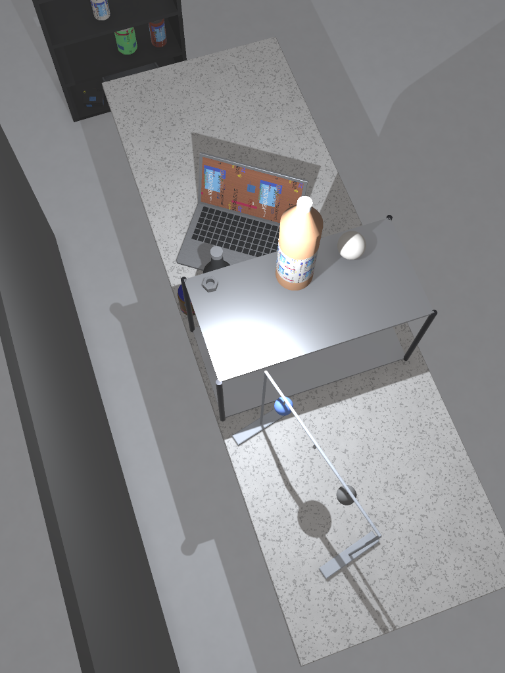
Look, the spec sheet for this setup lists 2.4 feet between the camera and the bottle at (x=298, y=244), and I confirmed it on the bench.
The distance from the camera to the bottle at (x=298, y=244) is 2.4 feet.
